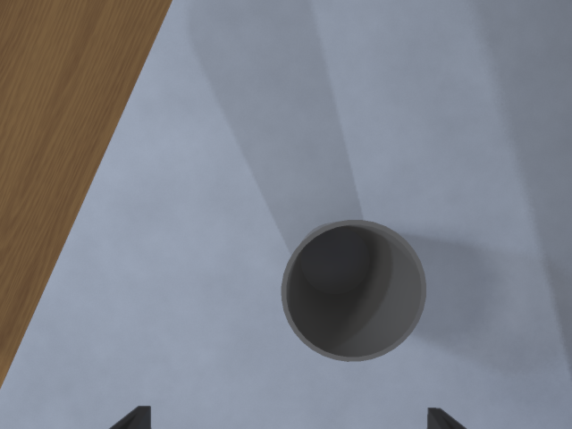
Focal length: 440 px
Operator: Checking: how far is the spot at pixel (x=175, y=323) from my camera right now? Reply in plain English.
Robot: Somewhere near 14 in.
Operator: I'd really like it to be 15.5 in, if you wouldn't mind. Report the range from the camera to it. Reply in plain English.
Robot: It's roughly 14 in from the lens.
